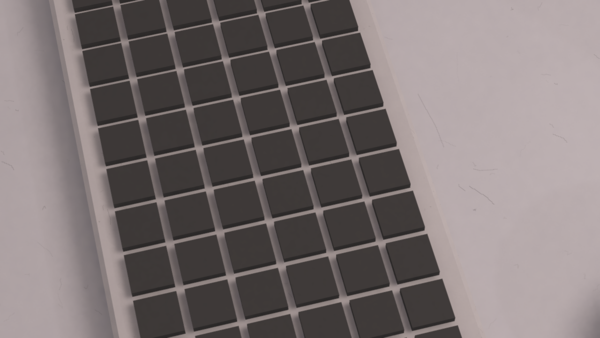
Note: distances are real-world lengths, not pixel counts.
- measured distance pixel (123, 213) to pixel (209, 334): 6 cm
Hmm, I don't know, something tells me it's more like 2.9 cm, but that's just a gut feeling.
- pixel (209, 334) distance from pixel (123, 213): 6 cm
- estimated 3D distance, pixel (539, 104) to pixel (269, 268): 13.6 cm
